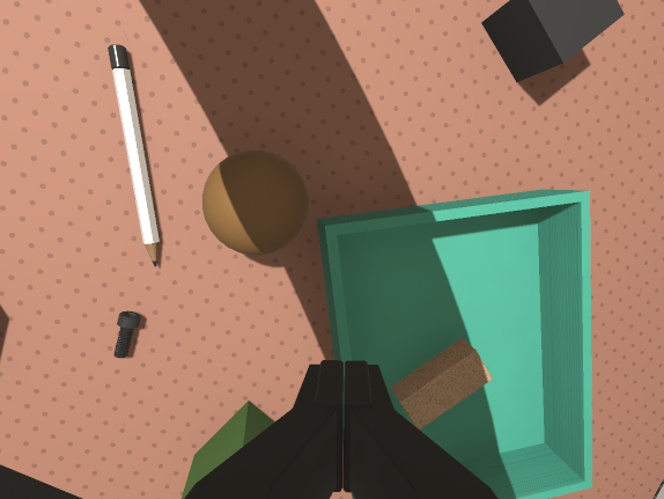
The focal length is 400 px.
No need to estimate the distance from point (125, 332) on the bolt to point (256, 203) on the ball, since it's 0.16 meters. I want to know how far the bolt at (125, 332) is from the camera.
Around 0.319 meters
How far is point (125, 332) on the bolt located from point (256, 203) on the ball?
0.16 meters
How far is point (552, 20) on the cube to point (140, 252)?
Around 0.349 meters
